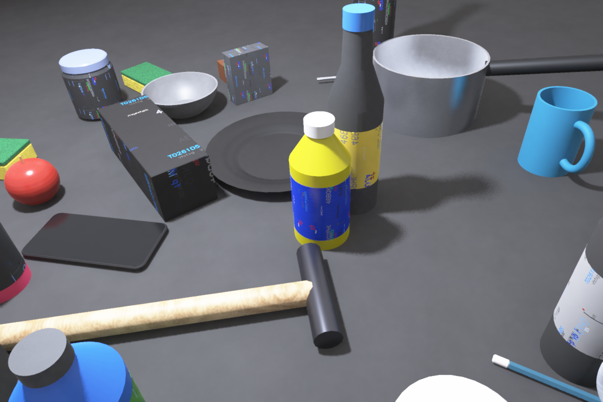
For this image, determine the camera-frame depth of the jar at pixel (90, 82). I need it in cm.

71.5

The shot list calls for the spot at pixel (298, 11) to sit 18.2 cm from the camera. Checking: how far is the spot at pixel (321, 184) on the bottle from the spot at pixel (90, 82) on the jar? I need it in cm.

47.8

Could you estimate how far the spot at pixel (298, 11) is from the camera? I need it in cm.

117.3

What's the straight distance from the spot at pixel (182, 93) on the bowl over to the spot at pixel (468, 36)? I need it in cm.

62.4

